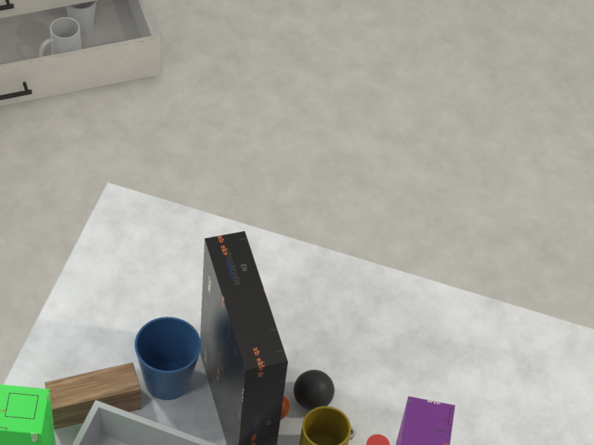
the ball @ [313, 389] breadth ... 0.05 metres.
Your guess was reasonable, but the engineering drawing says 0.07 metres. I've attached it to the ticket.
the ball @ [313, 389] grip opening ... 0.07 metres.
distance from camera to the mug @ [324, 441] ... 2.67 metres.
